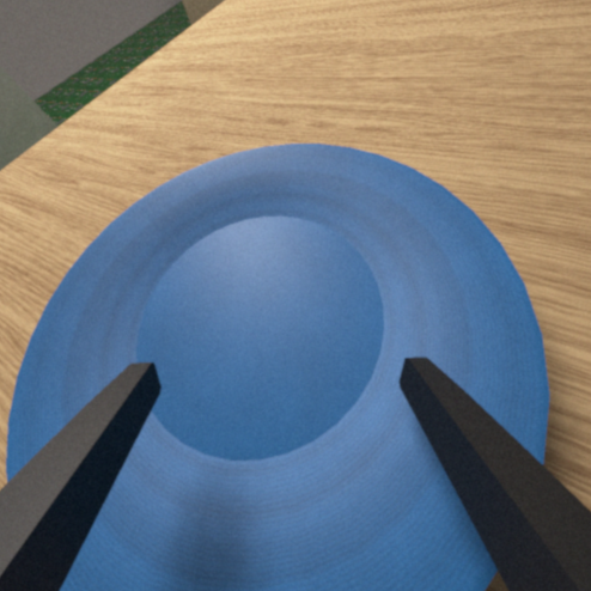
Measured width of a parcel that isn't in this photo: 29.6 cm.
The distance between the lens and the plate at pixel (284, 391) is 12 cm.
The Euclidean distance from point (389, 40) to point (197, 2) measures 144.5 cm.
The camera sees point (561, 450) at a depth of 10 cm.
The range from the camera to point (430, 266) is 12.8 cm.
